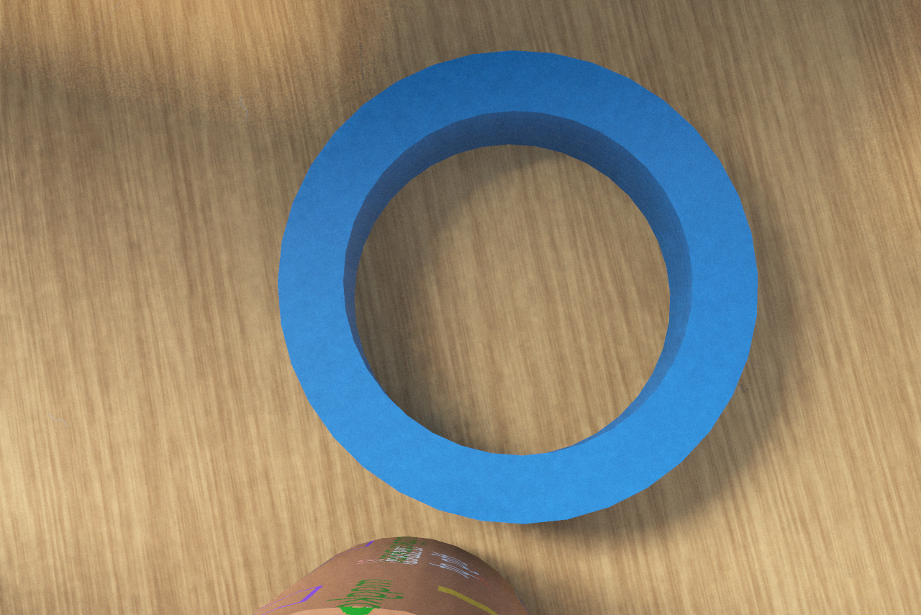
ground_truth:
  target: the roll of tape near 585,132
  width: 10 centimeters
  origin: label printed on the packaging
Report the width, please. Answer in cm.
10 centimeters
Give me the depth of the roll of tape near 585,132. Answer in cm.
22 centimeters
